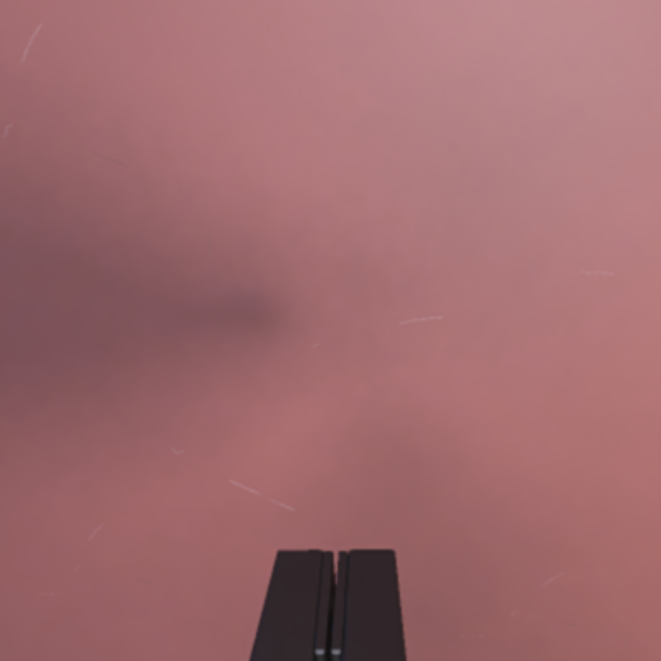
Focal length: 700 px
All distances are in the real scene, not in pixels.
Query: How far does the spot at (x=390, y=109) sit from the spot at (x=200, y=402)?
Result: 10.9 cm.
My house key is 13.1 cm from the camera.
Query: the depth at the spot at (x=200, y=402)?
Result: 22.4 cm.
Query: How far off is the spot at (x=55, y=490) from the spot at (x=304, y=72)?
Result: 17 cm.
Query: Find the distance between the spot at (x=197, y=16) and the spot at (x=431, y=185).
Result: 6.7 cm.
